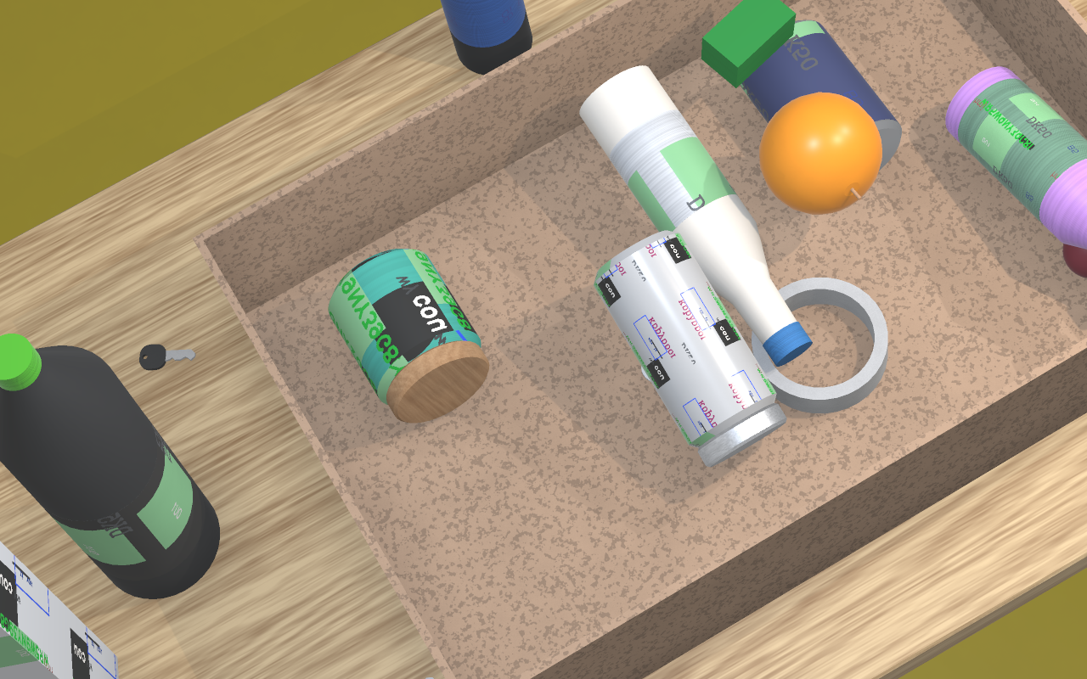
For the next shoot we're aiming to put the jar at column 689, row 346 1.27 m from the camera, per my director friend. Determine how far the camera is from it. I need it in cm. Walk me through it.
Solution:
Physical size ≈ 6.8 cm
Endpoints: (645, 373), (732, 321)
Size in pixels = √((732 - 645)² + (373 - 321)²) = 101 px
Focal length ≈ 2240 px
Depth = focal length · physical size / size in pixels = 2240 · 6.8 / 101 = 150.8 cm
